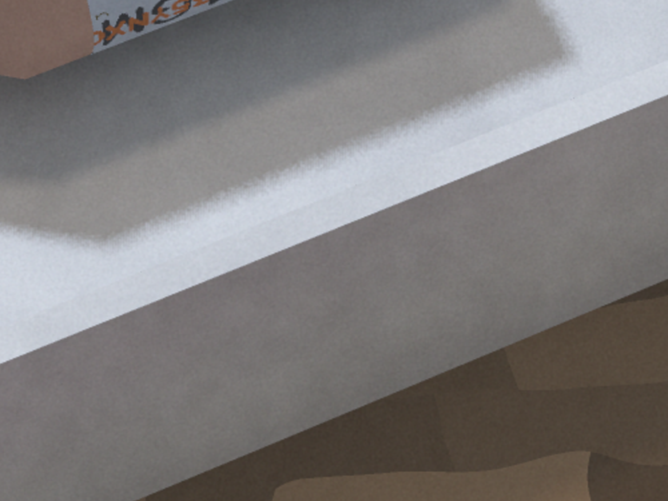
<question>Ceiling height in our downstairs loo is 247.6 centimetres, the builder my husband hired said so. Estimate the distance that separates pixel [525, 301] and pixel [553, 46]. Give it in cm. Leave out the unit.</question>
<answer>7.8</answer>
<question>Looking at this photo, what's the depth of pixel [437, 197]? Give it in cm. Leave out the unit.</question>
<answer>78.4</answer>
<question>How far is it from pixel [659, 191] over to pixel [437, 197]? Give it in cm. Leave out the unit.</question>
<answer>6.2</answer>
